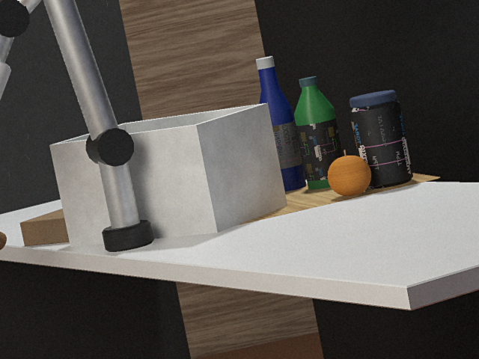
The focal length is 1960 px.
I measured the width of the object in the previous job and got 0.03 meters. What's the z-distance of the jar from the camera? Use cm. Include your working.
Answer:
True size: about 8.2 cm
Edges: (355, 144), (405, 135)
Size in pixels = sqrt((405 - 355)^2 + (144 - 135)^2) = 51 px
Distance = focal length * true size / size in pixels = 1960 * 8.2 / 51 = 315.1 cm
